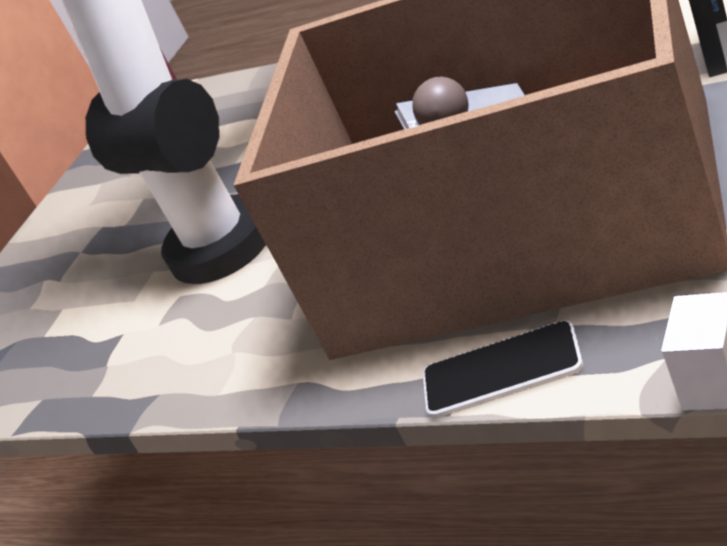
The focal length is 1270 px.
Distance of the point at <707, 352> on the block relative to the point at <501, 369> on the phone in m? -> 0.219
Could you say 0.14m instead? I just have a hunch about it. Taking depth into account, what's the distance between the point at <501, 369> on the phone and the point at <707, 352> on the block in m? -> 0.219
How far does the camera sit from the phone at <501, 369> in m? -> 1.141
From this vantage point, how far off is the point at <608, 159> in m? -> 1.082
